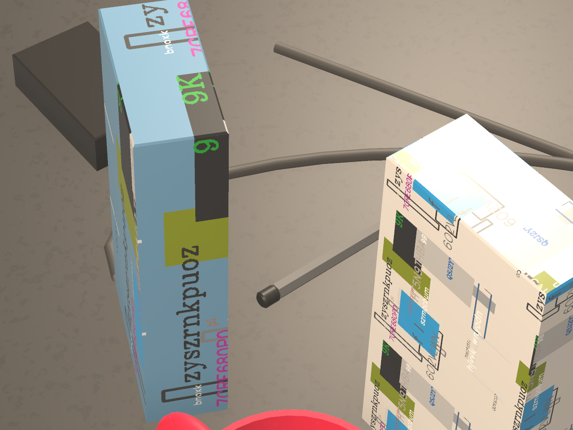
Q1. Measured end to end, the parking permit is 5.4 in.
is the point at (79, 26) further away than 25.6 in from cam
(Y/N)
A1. Y

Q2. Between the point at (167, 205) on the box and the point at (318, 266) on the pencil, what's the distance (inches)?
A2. 6.7 in

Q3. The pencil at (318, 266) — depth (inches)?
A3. 33.8 in

